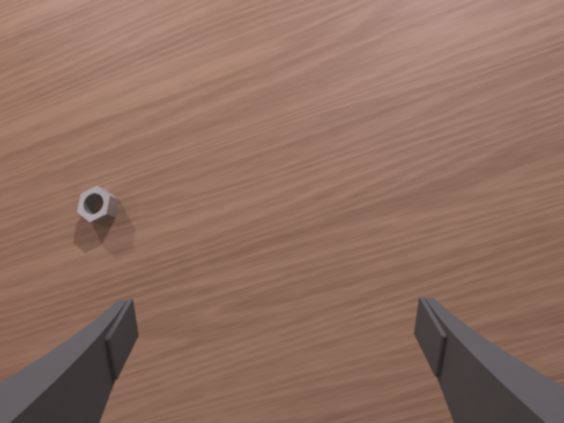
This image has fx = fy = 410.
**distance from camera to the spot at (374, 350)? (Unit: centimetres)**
17.1

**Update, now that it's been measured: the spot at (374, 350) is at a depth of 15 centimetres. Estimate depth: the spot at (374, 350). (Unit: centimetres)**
15

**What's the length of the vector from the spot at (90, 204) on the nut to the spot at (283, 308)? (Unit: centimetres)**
9.7

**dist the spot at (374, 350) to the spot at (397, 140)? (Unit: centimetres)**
8.3

